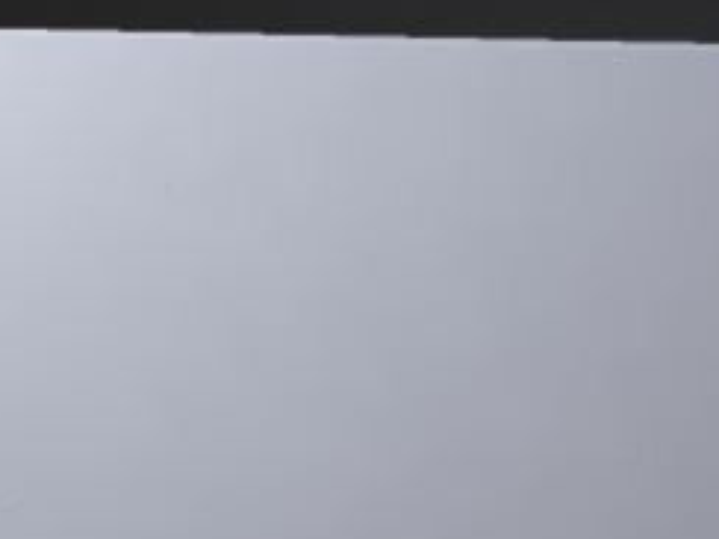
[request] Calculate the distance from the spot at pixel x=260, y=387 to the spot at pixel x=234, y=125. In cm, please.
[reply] 4.9
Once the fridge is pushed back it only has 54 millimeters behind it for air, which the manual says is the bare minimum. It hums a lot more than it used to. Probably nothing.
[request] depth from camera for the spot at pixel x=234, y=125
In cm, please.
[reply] 18.7
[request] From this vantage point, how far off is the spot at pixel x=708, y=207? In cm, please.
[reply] 14.3
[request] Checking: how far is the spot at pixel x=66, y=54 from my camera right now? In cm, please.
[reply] 21.3
